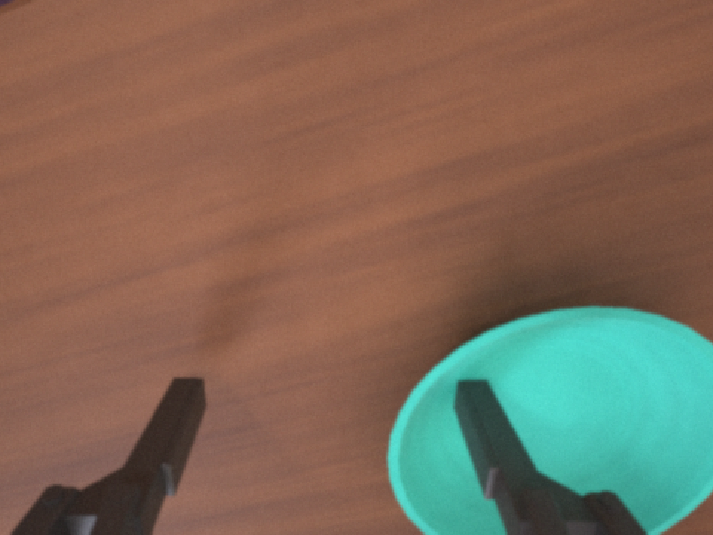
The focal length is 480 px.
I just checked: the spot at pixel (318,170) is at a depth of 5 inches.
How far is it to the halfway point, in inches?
2.5 inches
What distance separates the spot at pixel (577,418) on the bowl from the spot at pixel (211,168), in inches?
about 5.5 inches
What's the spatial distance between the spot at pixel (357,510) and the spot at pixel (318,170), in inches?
about 5.2 inches
